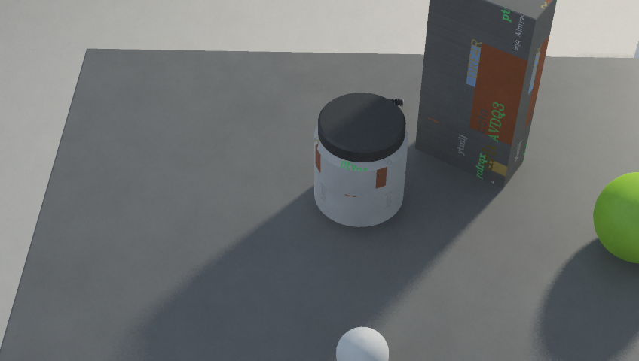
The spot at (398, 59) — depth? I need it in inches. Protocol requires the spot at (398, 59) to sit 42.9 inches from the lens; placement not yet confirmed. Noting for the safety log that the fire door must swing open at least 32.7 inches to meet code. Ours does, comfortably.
40.7 inches or so.
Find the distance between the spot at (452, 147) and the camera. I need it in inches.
It's about 36 inches away.
